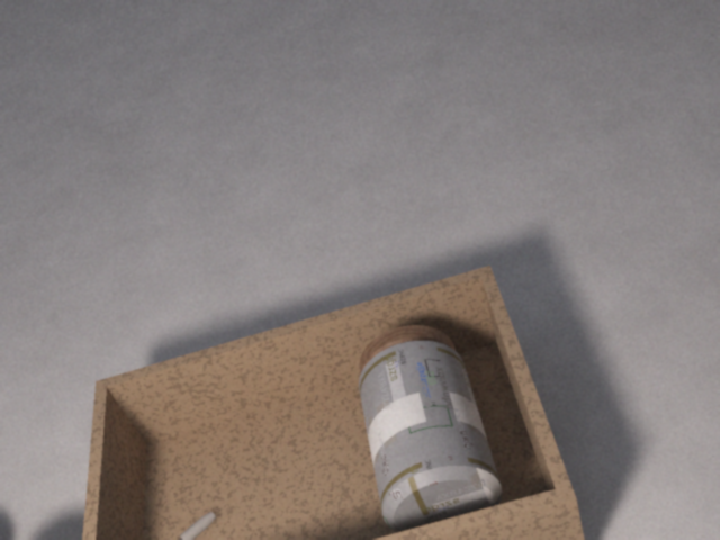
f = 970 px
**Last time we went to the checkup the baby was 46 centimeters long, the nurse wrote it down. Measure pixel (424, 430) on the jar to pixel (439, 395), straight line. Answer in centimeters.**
3 centimeters.

